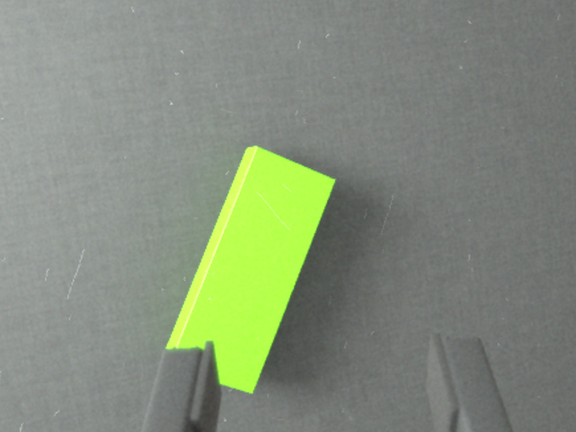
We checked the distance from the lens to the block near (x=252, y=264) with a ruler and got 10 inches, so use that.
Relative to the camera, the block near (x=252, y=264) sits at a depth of 10 inches.
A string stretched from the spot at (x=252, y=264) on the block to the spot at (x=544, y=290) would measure 6 inches.
